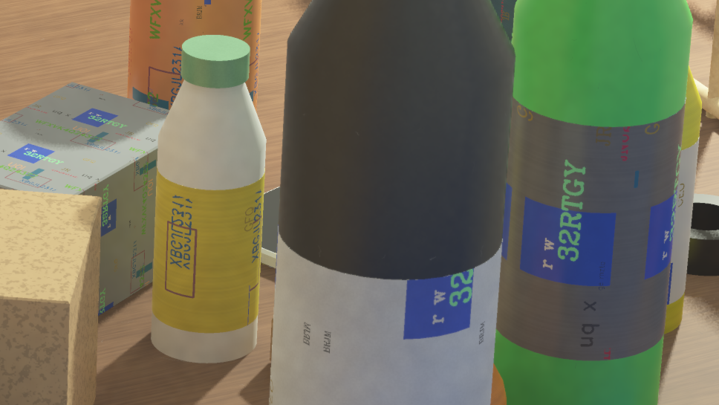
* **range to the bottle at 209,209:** 1.82 meters
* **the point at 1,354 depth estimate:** 1.69 meters
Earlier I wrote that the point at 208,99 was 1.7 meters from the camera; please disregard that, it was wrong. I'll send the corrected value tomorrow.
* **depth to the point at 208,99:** 1.81 meters
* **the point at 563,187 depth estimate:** 1.75 meters
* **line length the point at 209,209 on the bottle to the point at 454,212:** 0.27 meters
